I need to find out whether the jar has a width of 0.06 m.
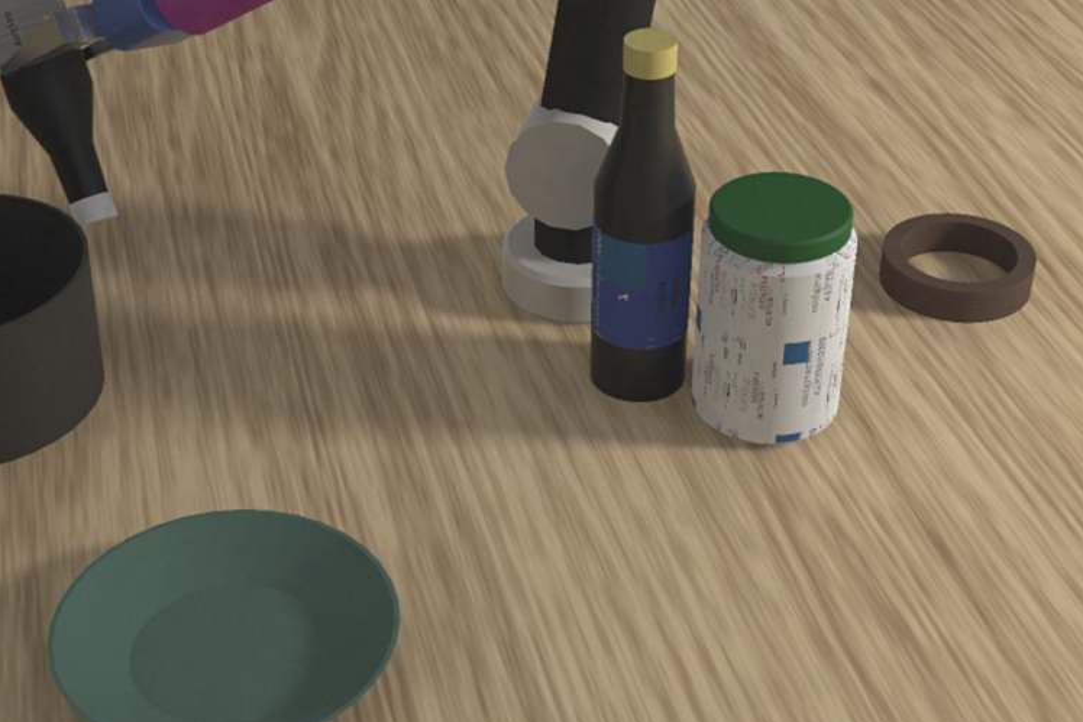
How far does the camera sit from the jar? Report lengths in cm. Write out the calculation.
True size ≈ 8.5 cm
Edge pixels: (696, 303), (847, 312)
Size in pixels = √((847 − 696)² + (312 − 303)²) = 151 px
Focal length ≈ 1840 px
Distance from the camera = focal length × true size / size in pixels = 1840 × 8.5 / 151 = 103.6 cm
